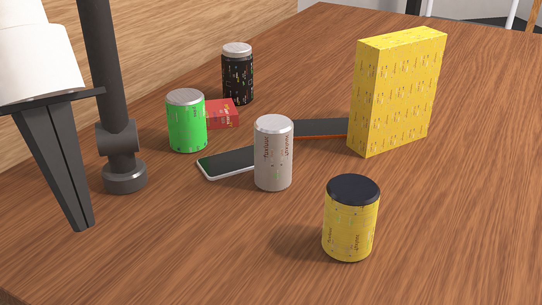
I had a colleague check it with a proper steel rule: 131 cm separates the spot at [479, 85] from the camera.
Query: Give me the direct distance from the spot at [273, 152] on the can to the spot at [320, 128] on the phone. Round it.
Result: 27 cm
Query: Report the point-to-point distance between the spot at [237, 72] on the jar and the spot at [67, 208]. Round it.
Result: 79 cm
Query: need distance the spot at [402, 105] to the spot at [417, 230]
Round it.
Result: 28 cm
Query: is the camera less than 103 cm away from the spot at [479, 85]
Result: no
